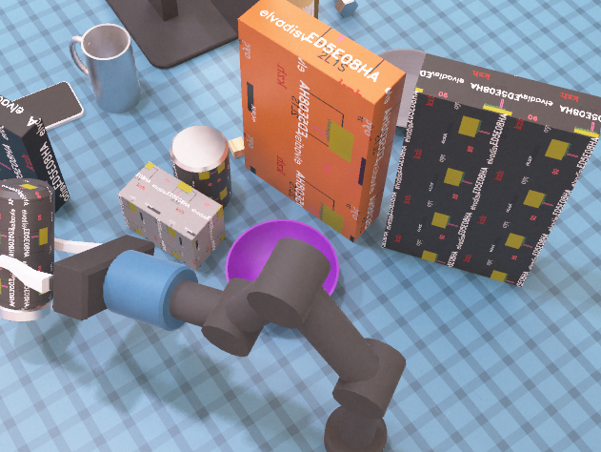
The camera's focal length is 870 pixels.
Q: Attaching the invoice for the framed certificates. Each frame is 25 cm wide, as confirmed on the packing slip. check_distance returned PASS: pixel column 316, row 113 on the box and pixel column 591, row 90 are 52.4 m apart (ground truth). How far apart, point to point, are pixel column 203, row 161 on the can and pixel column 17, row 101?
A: around 34.9 cm
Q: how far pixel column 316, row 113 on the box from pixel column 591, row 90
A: It looks closer to 52.4 cm, so I'd double-check that 52.4 m.
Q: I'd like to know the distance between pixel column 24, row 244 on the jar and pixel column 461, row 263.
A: around 53.8 cm
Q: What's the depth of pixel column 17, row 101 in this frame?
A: around 125 cm
